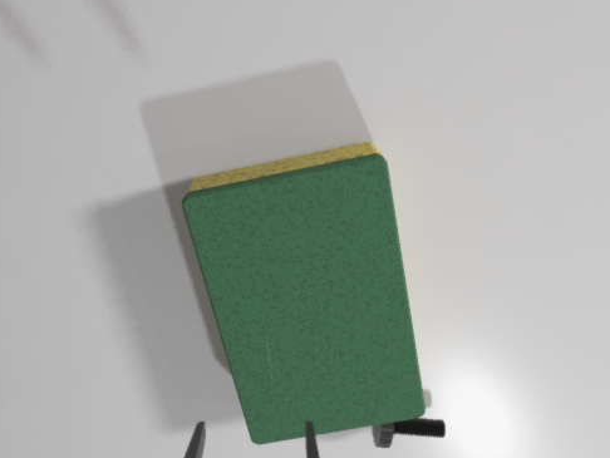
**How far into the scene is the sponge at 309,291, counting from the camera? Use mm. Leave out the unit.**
200

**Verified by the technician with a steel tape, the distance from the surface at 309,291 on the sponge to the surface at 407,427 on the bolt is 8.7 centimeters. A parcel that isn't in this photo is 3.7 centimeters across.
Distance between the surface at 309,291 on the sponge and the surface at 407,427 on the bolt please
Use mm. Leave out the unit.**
87

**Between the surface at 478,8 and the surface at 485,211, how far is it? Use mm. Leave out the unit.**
77

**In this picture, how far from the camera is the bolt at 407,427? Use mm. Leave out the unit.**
240

